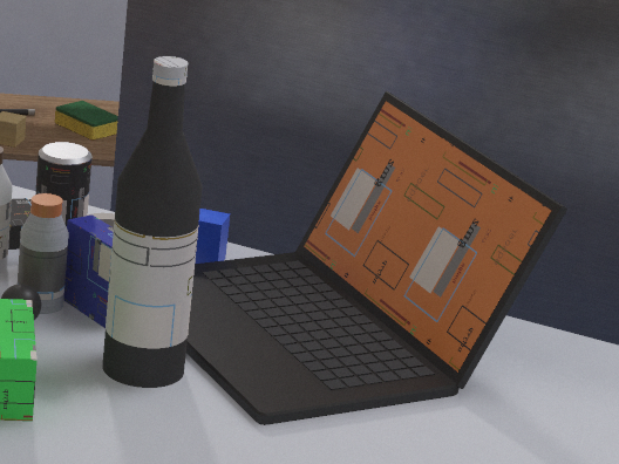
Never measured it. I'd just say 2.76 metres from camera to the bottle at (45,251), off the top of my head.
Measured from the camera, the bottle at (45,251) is 2.12 metres away.
